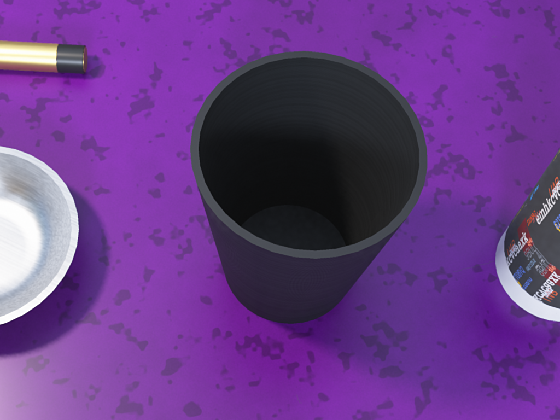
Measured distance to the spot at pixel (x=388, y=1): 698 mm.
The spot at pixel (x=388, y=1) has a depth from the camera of 698 mm.
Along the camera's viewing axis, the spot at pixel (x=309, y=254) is 446 mm out.
